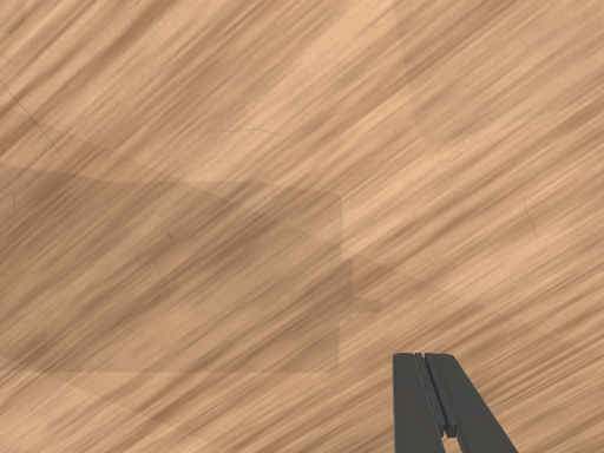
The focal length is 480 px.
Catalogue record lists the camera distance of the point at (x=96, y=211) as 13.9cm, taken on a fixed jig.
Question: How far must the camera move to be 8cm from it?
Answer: That comes to 5.9cm.

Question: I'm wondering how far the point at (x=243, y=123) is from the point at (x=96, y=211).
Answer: Straight line: 5.1cm.

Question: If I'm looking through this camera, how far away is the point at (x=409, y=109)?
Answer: 12.9cm from the camera.

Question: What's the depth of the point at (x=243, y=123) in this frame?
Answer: Depth: 13cm.

